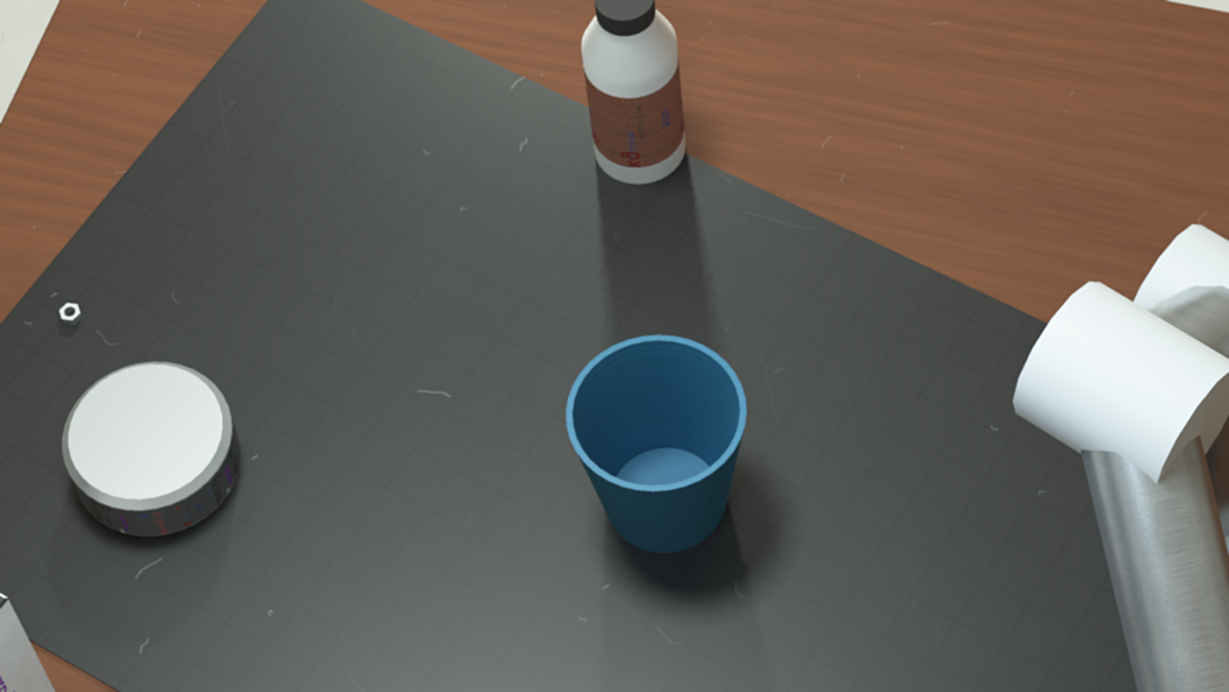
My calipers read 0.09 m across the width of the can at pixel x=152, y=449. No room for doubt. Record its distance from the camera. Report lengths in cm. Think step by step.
Real size = 9.0 cm (from the question)
Edge pixels: (74, 483), (230, 414)
Apparent size = √((230 − 74)² + (483 − 414)²) = 171 px
Focal length ≈ 3140 px
Depth = focal length × real size / apparent size = 3140 × 9.0 / 171 = 165.3 cm
